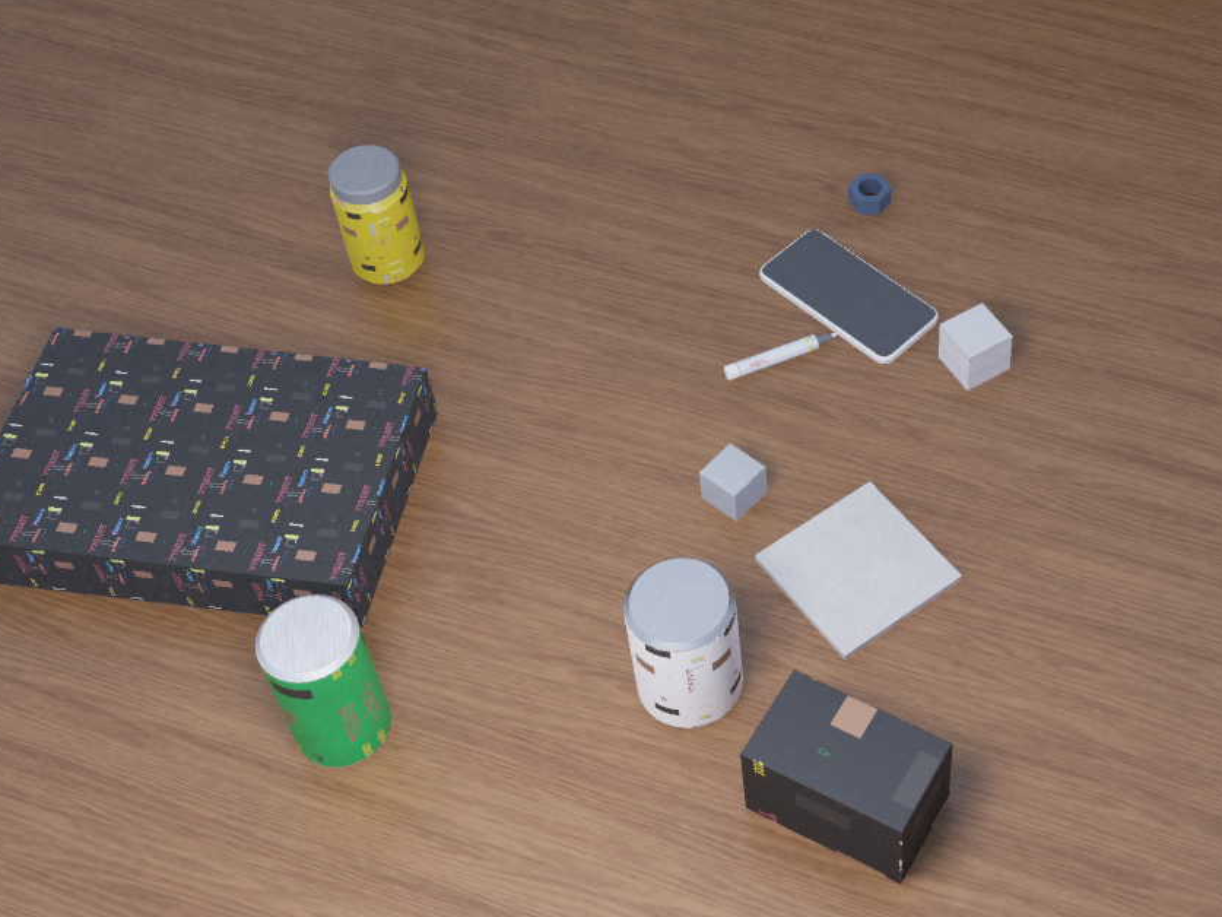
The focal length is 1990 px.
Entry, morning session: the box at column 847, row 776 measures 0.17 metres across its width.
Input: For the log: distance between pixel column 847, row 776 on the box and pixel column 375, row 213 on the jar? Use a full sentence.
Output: Measured in 3D, the distance from pixel column 847, row 776 on the box to pixel column 375, row 213 on the jar is 0.8 metres.
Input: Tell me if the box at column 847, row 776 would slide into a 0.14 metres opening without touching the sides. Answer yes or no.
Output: No
